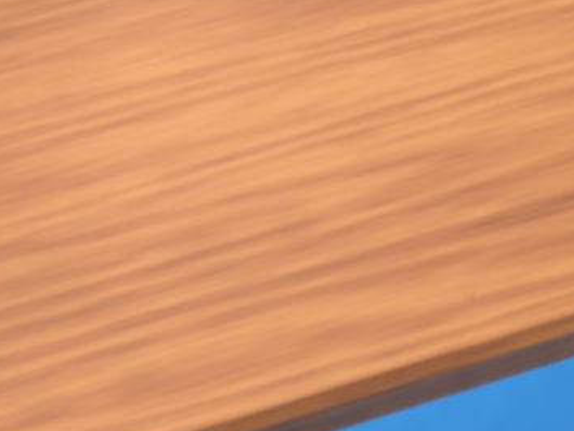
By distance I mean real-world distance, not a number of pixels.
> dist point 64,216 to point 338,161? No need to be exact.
about 0.04 m
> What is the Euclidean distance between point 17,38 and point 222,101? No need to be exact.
about 0.03 m
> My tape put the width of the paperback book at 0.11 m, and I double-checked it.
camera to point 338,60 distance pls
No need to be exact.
about 0.15 m
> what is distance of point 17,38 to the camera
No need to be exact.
about 0.15 m
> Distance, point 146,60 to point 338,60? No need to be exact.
about 0.03 m
